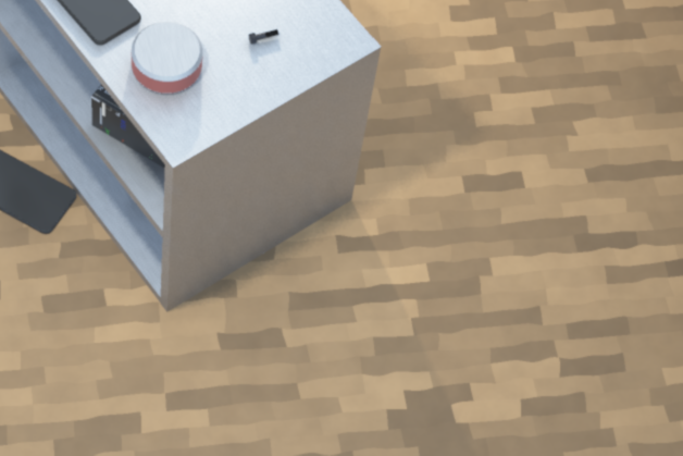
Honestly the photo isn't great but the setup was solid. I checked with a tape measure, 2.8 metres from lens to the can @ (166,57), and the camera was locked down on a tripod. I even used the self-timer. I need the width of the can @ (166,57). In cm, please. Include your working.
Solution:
Depth = 280.0 cm (as stated)
Endpoints: (132, 57), (201, 57)
Apparent size = 201 - 132 = 69 px
Focal length ≈ 2090 px
Real size = depth · apparent size / focal length = 280.0 · 69 / 2090 = 9.2 cm
